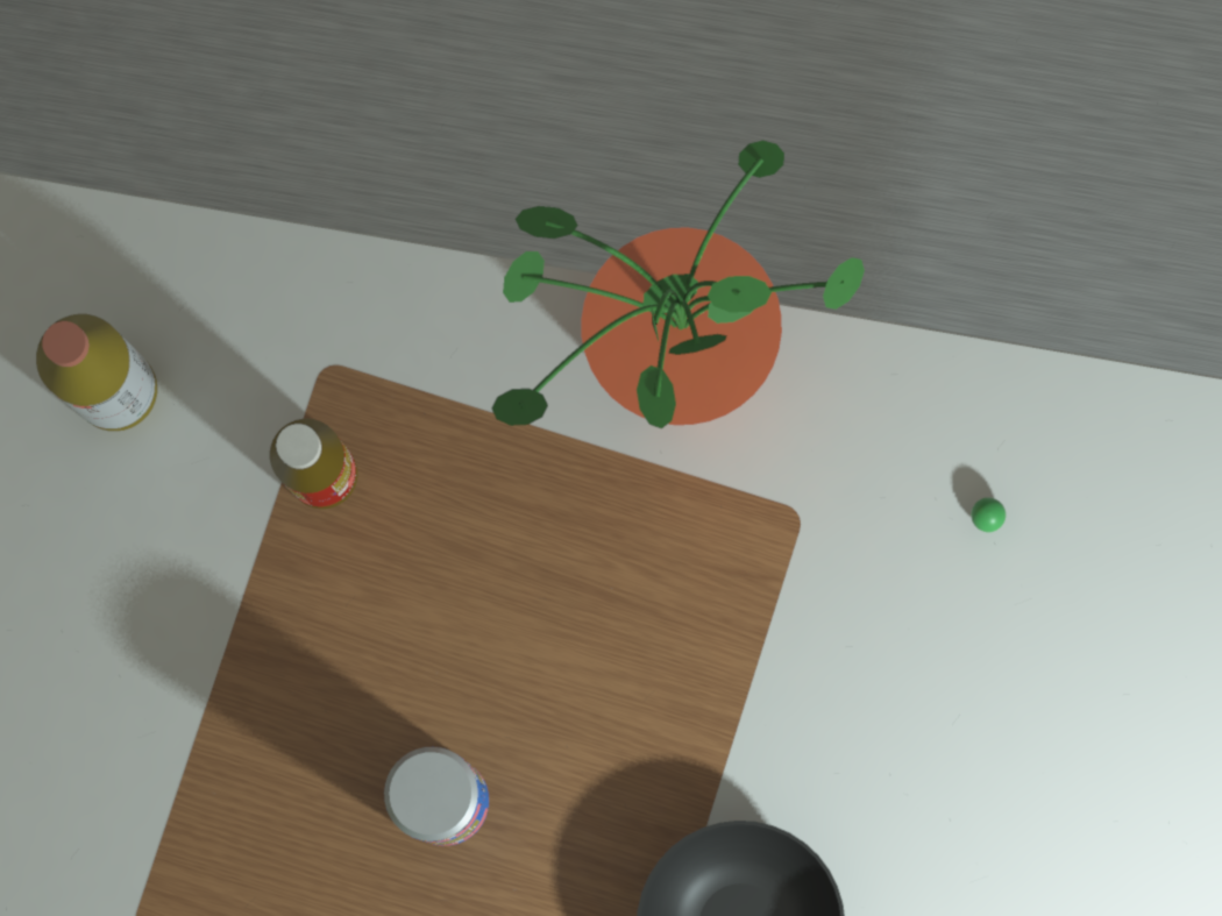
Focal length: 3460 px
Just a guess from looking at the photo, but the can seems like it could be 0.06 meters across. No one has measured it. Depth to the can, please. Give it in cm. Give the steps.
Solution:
Actual span ~ 7.5 cm
Edge pixels: (389, 773), (483, 820)
Span in pixels = sqrt((483 - 389)**2 + (820 - 773)**2) = 105 px
Distance from the camera = focal length * actual span / span in pixels = 3460 * 7.5 / 105 = 247.1 cm
